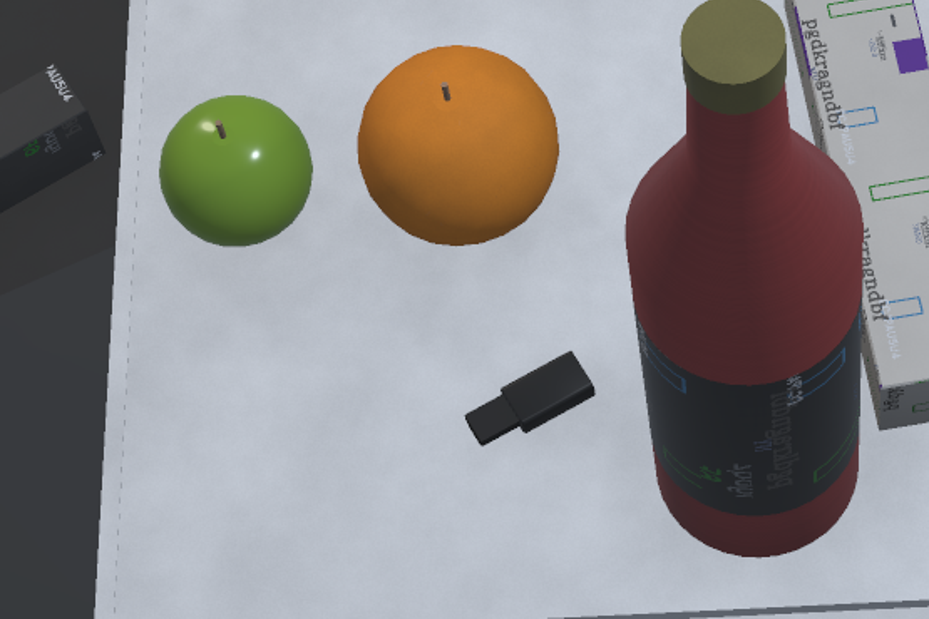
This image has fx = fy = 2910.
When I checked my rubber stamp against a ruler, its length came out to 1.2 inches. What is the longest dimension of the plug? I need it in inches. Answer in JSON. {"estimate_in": 1.9}
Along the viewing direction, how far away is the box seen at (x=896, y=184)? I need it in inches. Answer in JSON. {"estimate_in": 43.2}
